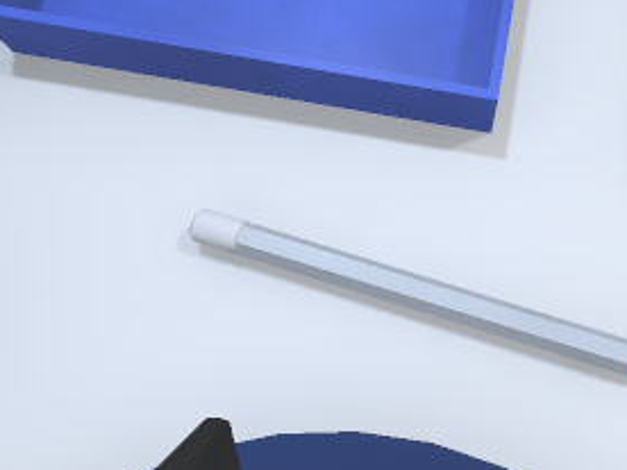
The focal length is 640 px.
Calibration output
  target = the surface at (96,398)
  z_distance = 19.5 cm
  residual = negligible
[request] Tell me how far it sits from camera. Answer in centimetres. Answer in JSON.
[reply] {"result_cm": 19.5}
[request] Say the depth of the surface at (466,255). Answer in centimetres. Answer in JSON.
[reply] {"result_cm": 18.7}
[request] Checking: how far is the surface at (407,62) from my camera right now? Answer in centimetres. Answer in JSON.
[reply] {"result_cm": 20.6}
